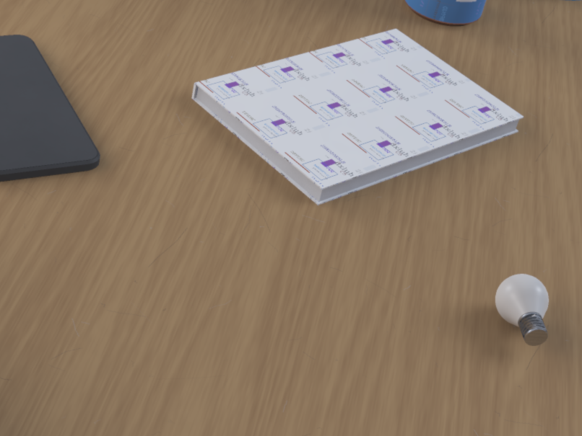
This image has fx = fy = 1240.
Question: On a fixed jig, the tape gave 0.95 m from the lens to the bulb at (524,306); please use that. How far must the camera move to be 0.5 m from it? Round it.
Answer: 0.45 m.

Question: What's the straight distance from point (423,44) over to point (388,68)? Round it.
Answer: 0.11 m.

